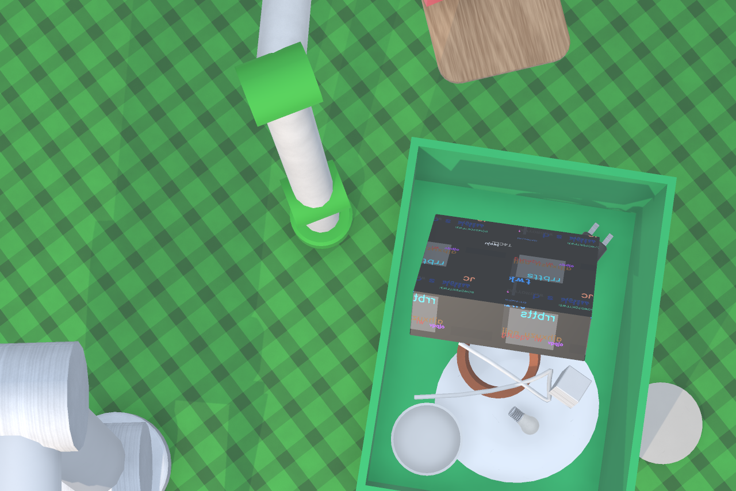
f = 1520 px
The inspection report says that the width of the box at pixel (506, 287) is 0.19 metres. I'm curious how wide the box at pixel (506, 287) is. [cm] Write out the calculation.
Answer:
Physical size ~ 19.0 cm (your figure)
No estimate is needed, so the answer is 19.0 cm.
